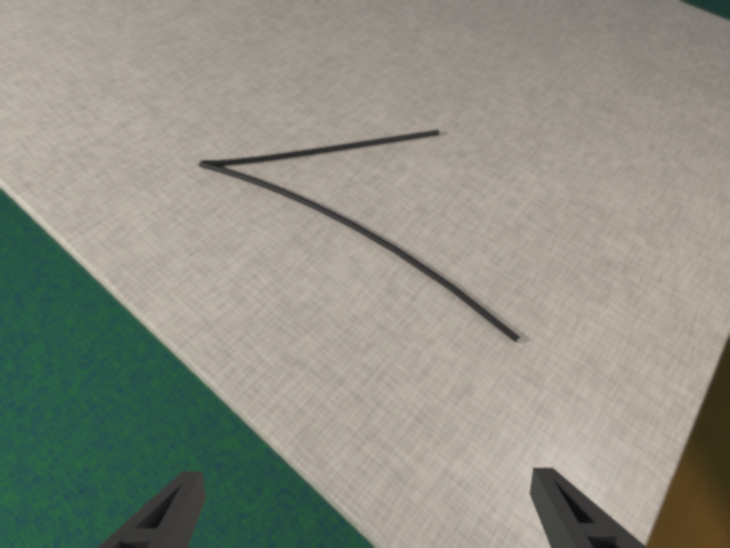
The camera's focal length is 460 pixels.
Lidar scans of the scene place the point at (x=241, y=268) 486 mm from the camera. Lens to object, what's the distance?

486 mm.

